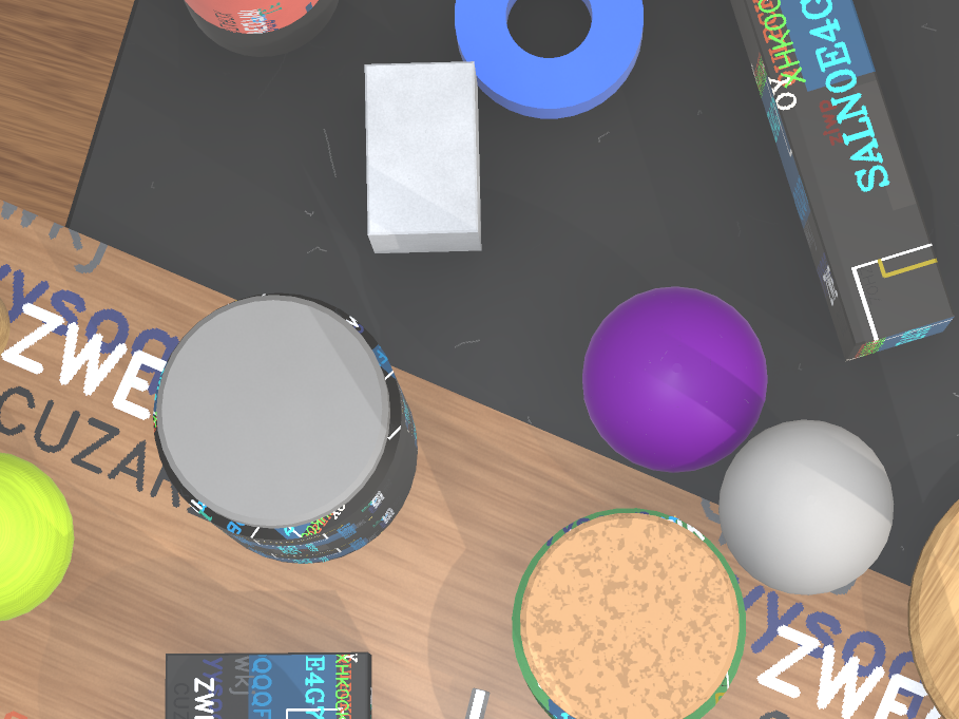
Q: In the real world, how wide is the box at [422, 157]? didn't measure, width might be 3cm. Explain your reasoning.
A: Depth ≈ 125.5 cm
Edge pixels: (366, 158), (477, 156)
Apparent size = √((477 − 366)² + (158 − 156)²) = 111 px
Focal length ≈ 3490 px
Real size = depth × apparent size / focal length = 125.5 × 111 / 3490 = 4.0 cm
